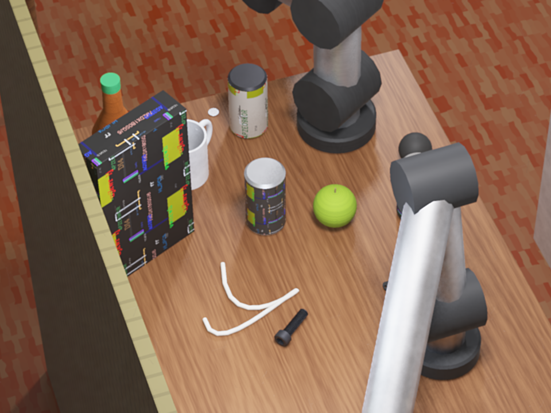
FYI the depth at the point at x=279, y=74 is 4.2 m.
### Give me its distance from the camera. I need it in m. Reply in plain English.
It's 4.2 m away.

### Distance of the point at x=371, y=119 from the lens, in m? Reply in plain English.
It's 3.16 m away.

